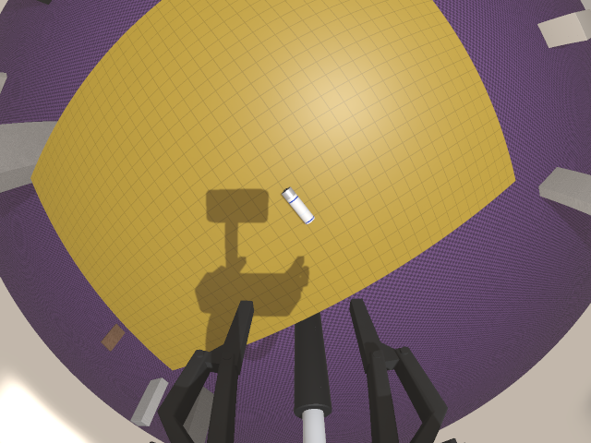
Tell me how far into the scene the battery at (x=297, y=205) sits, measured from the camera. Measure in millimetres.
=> 290 mm or so.
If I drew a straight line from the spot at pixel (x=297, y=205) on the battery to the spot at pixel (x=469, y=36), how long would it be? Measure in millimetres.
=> It comes to 1641 mm.
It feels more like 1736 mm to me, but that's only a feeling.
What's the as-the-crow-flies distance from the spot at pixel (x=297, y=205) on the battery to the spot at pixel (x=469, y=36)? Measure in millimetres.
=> Approximately 1641 mm.
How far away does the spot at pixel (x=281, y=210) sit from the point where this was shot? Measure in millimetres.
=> Its depth is about 307 mm.
